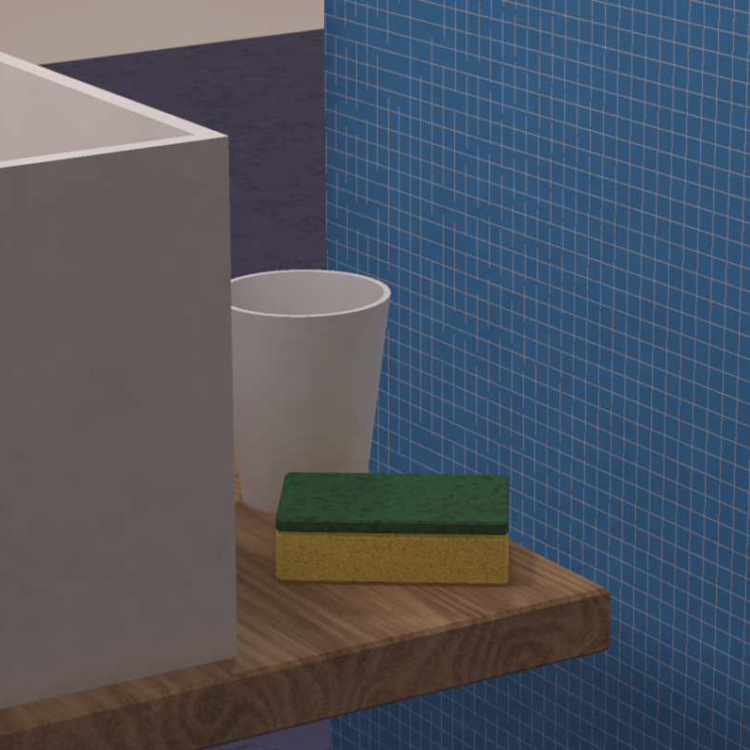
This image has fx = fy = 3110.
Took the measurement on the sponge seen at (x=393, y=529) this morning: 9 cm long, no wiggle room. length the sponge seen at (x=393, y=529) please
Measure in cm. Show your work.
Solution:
Physical size = 9.0 cm (as stated)
There's nothing to calculate: the length is 9.0 cm.
